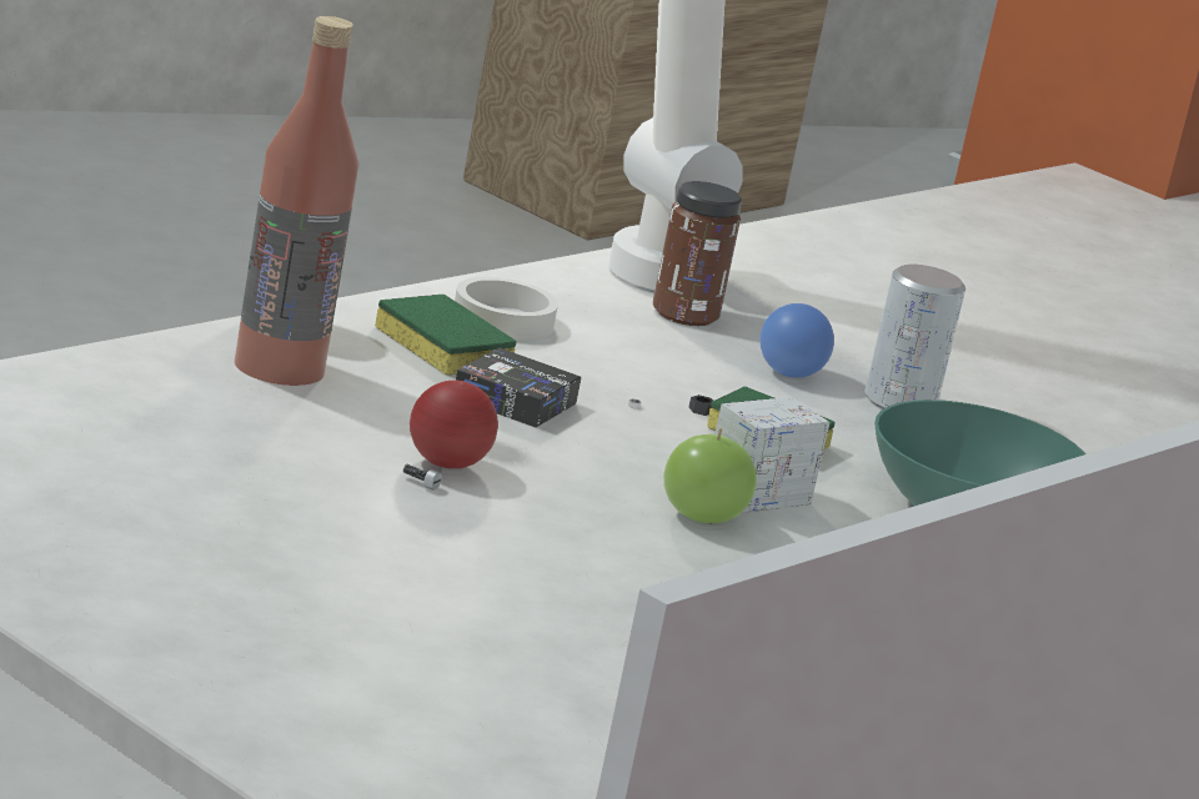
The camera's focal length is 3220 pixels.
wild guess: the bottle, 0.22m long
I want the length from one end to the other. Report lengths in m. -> 0.31
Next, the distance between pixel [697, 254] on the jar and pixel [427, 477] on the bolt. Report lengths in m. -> 0.52
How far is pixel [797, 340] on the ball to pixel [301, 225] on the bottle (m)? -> 0.49
